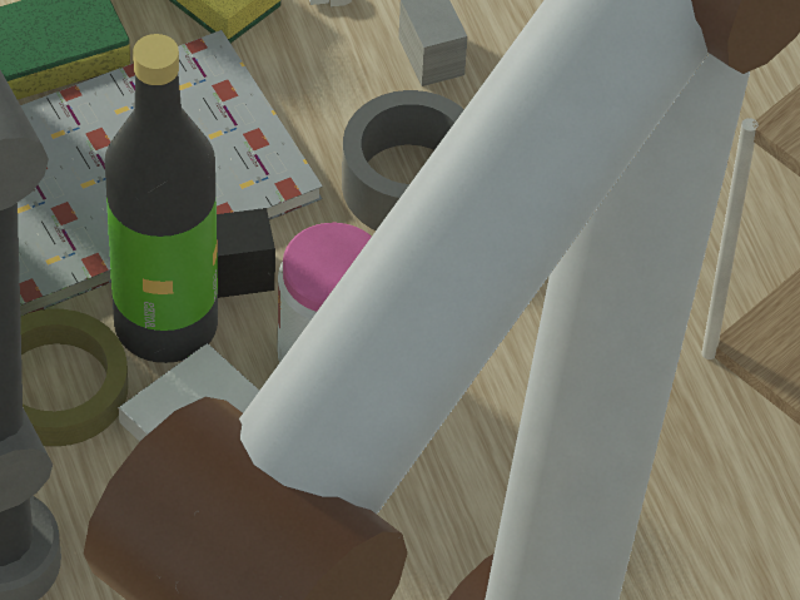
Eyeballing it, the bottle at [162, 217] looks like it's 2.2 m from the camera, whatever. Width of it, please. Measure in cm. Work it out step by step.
Distance from the camera ~ 247.3 cm
Edges: (107, 200), (216, 196)
Apparent span = sqrt((216 - 107)**2 + (200 - 196)**2) = 109 px
Focal length ~ 3600 px
Real span = distance from the camera * apparent span / focal length = 247.3 * 109 / 3600 = 7.5 cm
